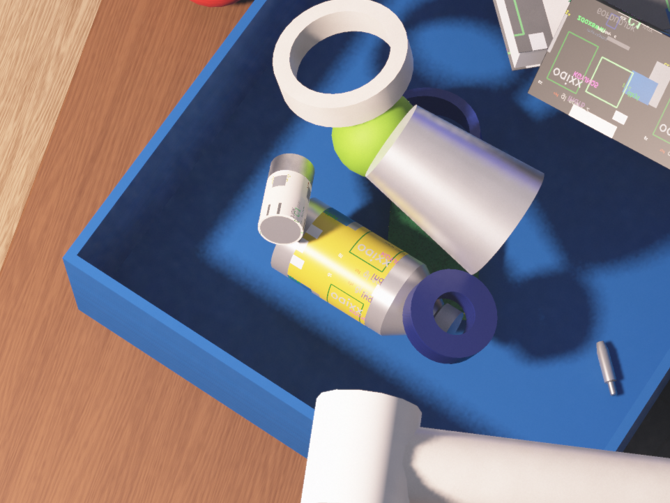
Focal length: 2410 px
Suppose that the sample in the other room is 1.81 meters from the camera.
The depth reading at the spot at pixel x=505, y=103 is 1.88 meters.
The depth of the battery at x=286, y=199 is 1.73 meters.
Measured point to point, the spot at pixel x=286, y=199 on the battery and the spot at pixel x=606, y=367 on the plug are 0.28 meters apart.
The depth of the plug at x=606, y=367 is 1.8 meters.
